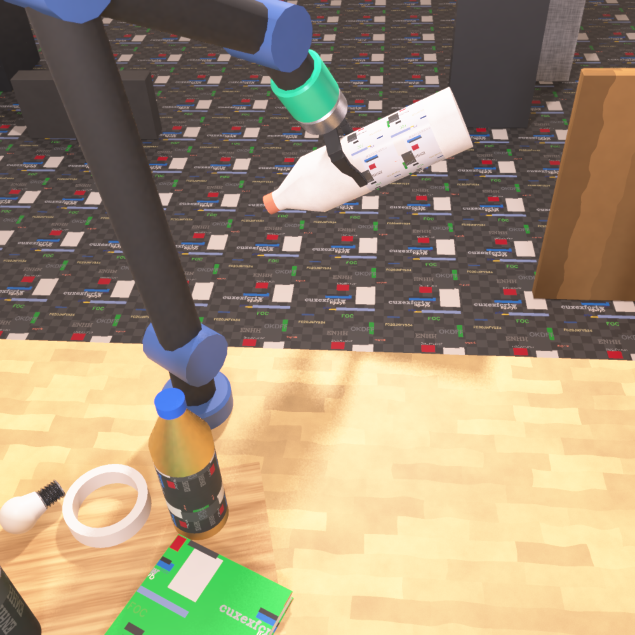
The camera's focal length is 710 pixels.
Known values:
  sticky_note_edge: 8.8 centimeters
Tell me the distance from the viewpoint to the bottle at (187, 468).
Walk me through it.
Physical size ≈ 6.4 cm
Edges: (156, 471), (216, 456)
Apparent size = sqrt((216 - 156)^2 + (471 - 456)^2) = 62 px
Depth = focal length * physical size / apparent size = 710 * 6.4 / 62 = 73.3 cm
